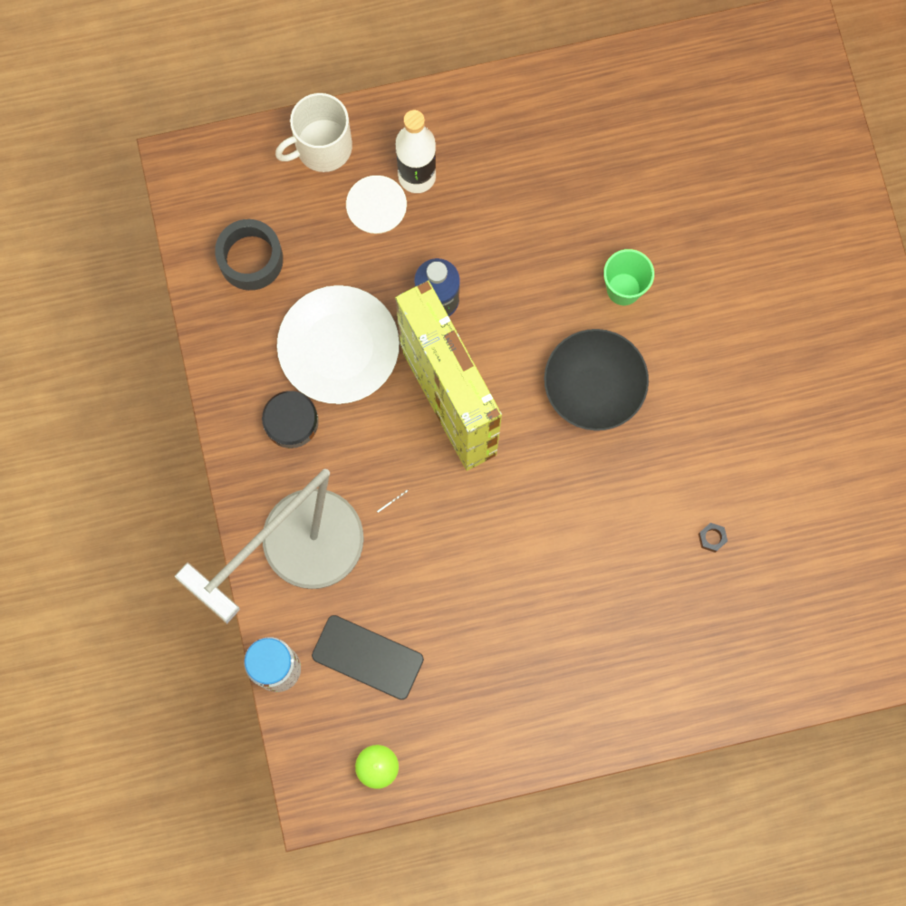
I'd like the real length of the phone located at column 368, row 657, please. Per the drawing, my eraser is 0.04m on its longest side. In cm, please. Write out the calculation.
Distance: about 263.1 cm
Endpoints: (319, 635), (415, 678)
Size in the image = sqrt((415 - 319)^2 + (678 - 635)^2) = 105 px
Focal length: about 1750 px
True size = distance * size in the image / focal length = 263.1 * 105 / 1750 = 15.8 cm
